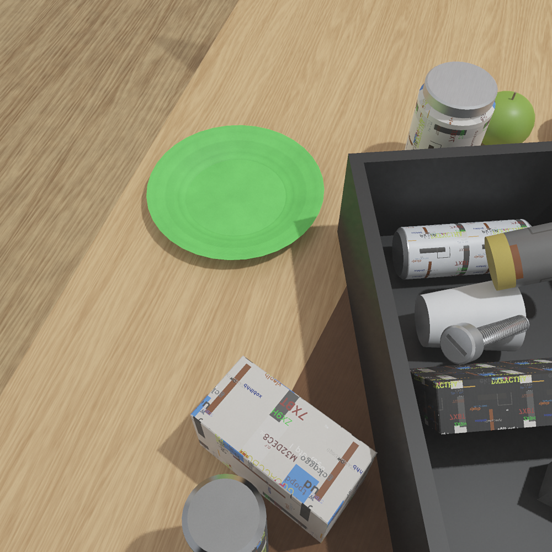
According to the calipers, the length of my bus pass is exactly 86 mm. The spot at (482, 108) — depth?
587 mm
